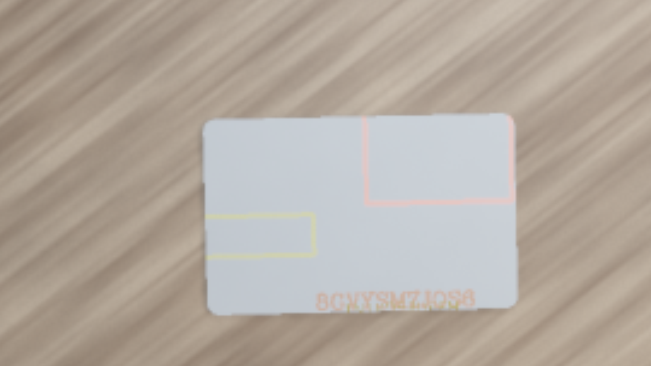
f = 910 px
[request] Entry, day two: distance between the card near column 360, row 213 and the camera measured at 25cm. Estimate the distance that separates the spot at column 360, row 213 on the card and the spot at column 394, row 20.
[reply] 5.4cm
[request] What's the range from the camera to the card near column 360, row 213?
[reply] Based on your figure, 25cm.
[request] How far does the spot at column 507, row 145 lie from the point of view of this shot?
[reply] The camera is 25.2cm from the spot at column 507, row 145.
